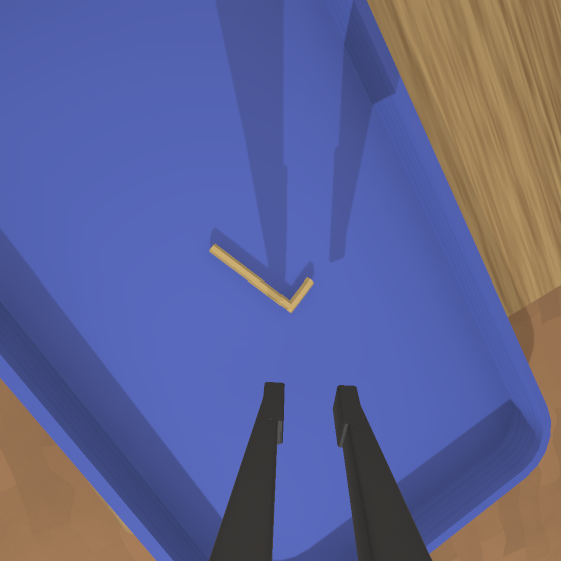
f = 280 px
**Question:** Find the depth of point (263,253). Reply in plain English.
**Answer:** Approximately 12.1 centimeters.

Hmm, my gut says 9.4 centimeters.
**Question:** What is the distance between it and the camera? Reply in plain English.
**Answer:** Maybe 12.1 centimeters.

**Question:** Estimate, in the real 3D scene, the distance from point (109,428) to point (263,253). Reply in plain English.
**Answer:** My estimate is 9.8 centimeters.

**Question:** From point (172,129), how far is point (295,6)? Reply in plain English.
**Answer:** That's roughly 7.2 centimeters.

